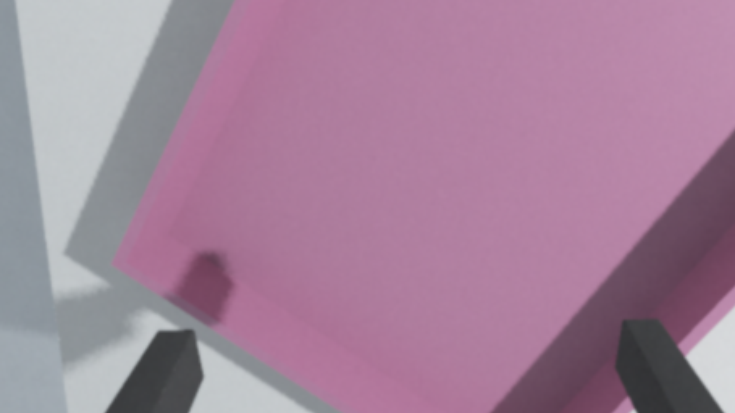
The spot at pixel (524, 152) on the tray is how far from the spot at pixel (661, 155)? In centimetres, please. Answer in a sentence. It's about 5.5 centimeters.
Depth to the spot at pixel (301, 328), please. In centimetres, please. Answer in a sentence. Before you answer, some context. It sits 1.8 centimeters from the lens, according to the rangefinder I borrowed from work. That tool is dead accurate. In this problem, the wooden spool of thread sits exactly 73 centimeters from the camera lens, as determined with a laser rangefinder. Roughly 30.3 centimeters. The 1.8 centimeters figure must have the wrong number or unit.
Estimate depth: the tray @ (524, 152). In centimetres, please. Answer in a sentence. The depth is 25.4 centimeters.
